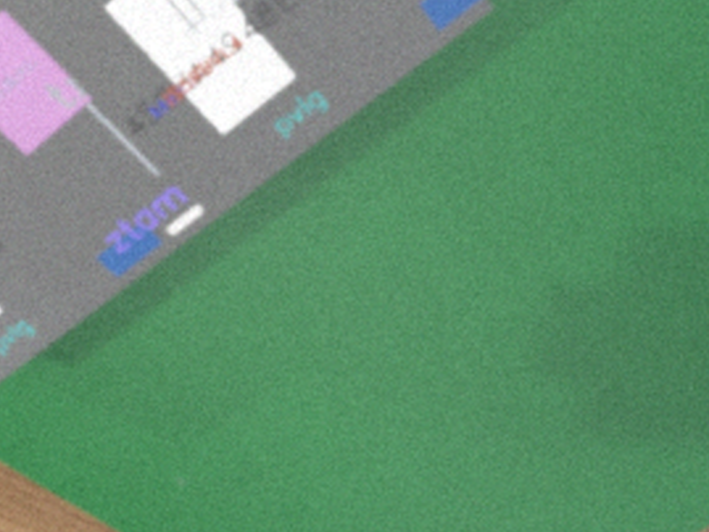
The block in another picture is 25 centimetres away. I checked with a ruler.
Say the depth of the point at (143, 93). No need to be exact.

Depth: 15 centimetres.

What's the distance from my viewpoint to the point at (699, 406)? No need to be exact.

The point at (699, 406) sits about 24 centimetres away.

